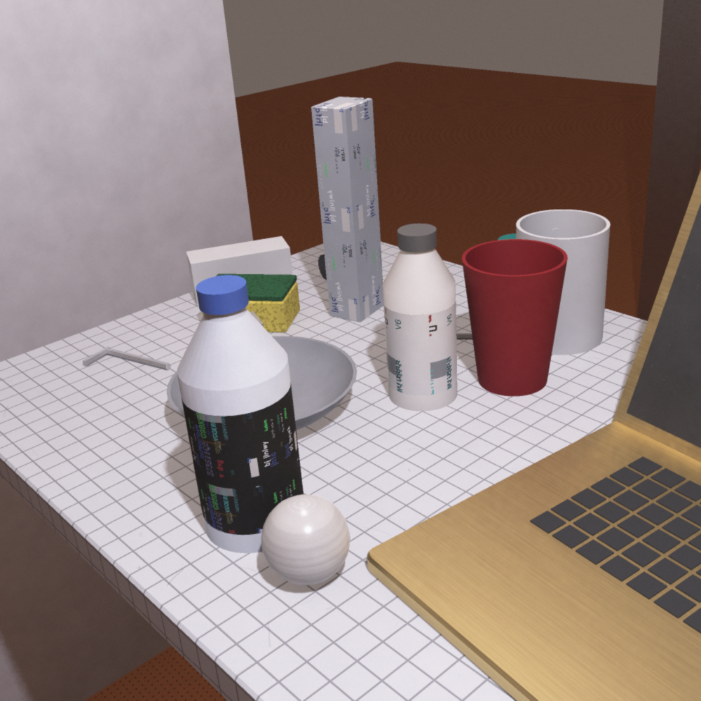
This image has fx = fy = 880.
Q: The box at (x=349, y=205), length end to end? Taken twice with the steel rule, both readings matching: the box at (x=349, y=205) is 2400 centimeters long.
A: That 2400 centimeters doesn't fit this picture. I'd estimate 21.6 centimeters.
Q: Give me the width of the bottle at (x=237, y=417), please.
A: 6.7 centimeters
